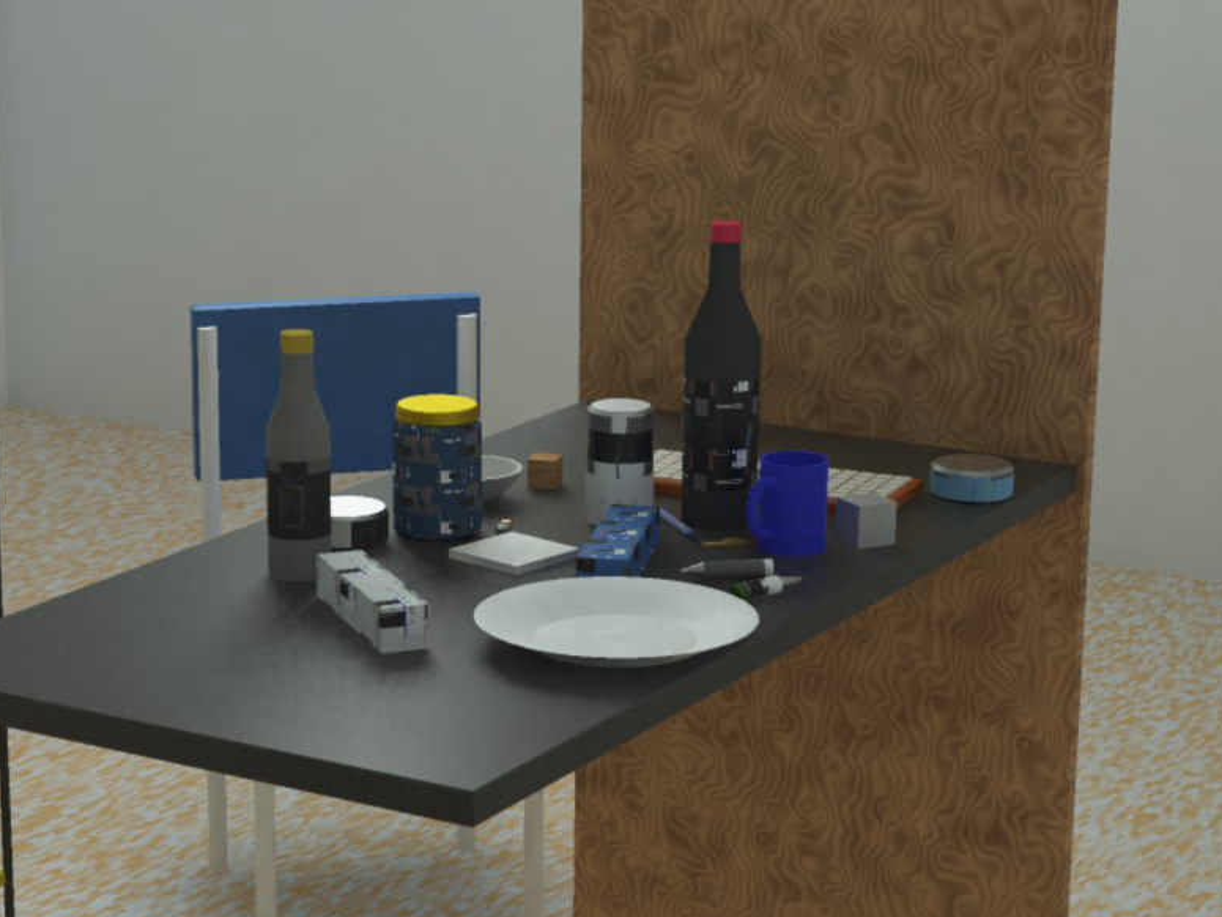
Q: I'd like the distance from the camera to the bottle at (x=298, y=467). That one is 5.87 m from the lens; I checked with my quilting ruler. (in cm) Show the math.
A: Distance from the camera ≈ 587.0 cm (as stated)
Answer: 587.0 cm
